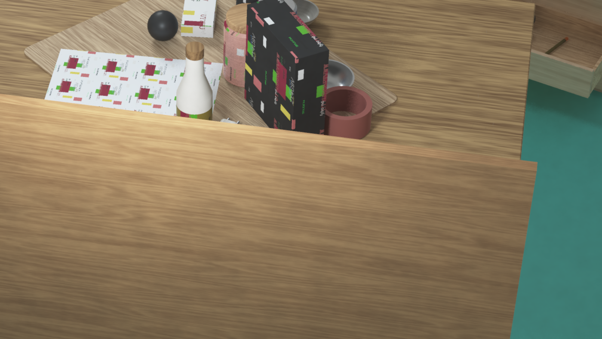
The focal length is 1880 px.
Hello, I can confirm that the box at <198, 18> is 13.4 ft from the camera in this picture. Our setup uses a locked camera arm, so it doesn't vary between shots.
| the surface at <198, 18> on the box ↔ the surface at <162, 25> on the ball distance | 0.3 ft. |
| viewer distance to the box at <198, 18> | 13.4 ft. |
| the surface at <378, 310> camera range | 11.3 ft. |
